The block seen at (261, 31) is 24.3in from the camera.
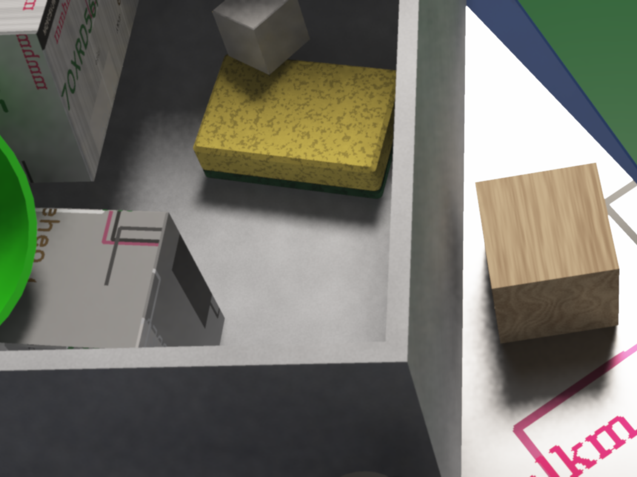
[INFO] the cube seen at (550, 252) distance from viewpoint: 21.4in
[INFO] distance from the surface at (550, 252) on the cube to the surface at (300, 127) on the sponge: 5.4in
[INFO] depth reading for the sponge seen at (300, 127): 24.5in
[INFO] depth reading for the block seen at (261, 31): 24.3in
